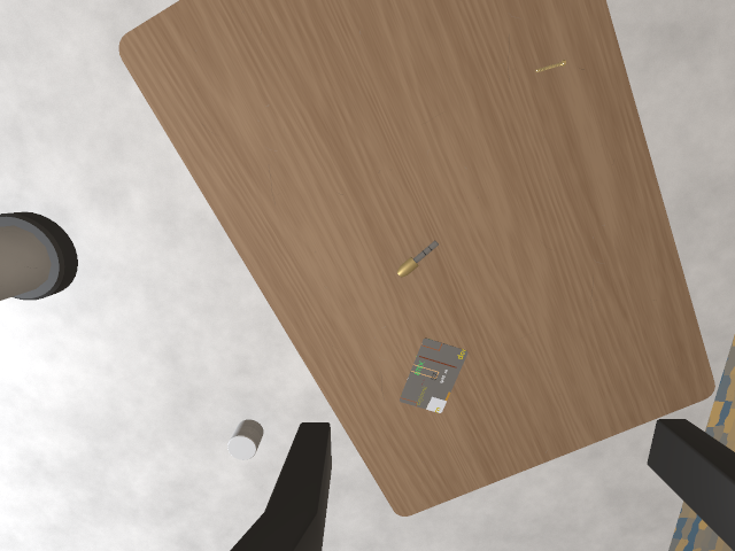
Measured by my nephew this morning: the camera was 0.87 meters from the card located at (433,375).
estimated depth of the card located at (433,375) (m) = 0.87
